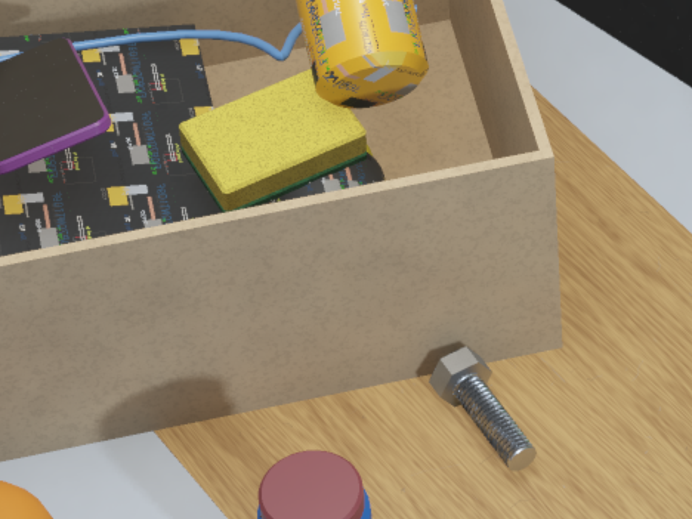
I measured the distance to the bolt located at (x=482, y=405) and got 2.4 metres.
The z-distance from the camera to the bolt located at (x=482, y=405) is 2.4 metres.
